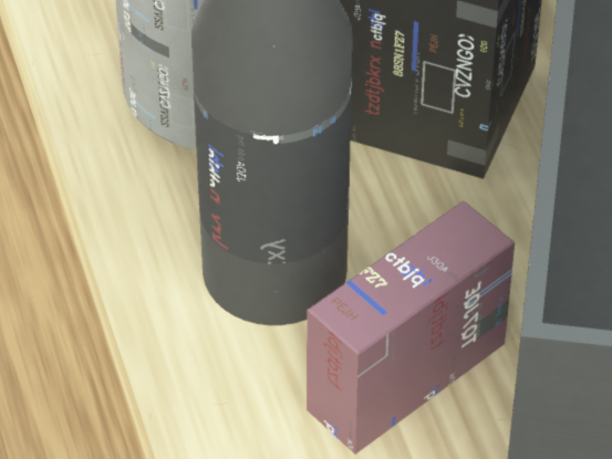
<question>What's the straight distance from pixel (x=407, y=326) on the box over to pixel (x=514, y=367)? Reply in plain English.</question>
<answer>The distance from pixel (x=407, y=326) on the box to pixel (x=514, y=367) is 8 centimeters.</answer>
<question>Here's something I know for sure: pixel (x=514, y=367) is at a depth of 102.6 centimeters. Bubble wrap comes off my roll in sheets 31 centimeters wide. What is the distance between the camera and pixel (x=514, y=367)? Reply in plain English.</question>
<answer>Pixel (x=514, y=367) sits 102.6 centimeters from the camera.</answer>
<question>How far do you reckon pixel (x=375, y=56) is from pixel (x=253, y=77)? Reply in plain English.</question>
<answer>In the real scene, pixel (x=375, y=56) and pixel (x=253, y=77) are separated by 13.6 centimeters, point to point.</answer>
